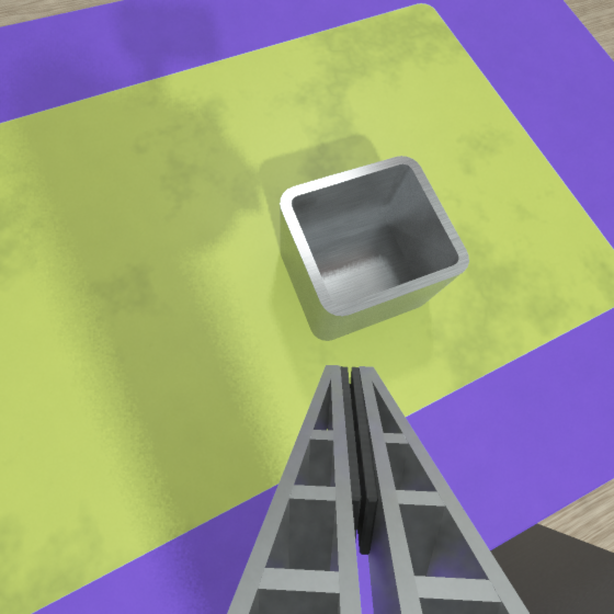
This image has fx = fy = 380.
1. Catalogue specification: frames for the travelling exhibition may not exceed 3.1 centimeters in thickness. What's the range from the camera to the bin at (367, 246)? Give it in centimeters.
approximately 29.4 centimeters
